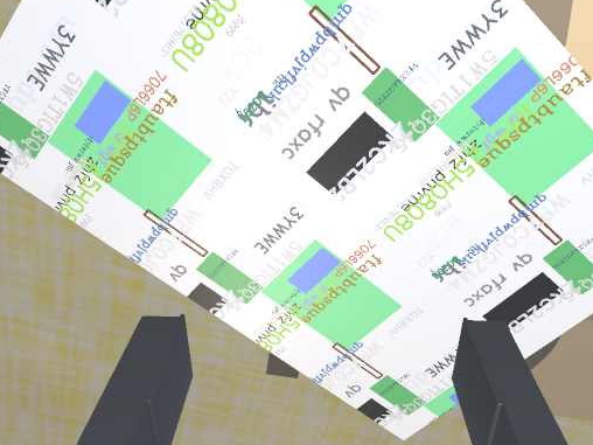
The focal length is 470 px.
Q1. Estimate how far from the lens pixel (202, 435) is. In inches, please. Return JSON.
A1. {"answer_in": 12.3}

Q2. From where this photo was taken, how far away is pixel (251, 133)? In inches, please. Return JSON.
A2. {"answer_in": 8.2}

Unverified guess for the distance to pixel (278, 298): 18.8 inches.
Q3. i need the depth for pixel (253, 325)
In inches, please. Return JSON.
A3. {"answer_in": 10.3}

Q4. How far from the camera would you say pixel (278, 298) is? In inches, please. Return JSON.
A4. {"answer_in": 9.9}

